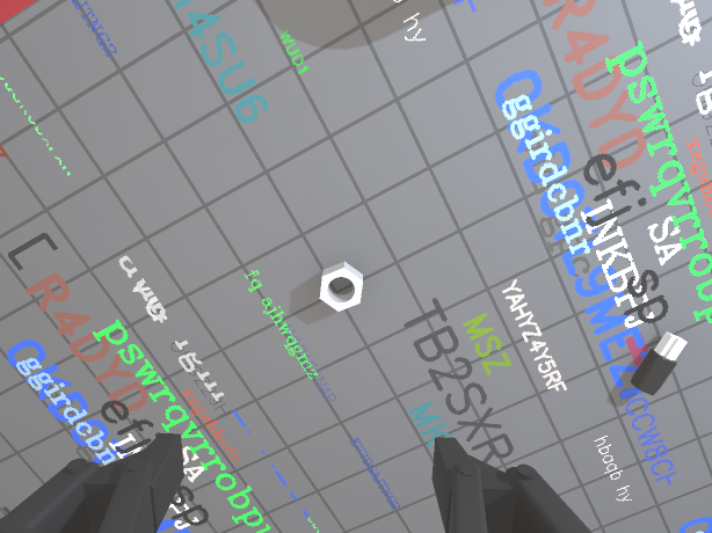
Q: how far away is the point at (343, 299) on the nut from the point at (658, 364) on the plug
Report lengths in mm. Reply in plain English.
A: approx 210 millimetres
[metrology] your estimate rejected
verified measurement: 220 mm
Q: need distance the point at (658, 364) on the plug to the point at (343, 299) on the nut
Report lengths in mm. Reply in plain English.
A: I'll go with the given 220 millimetres.
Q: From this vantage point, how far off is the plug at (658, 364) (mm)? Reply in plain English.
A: The camera is 337 millimetres from the plug at (658, 364).
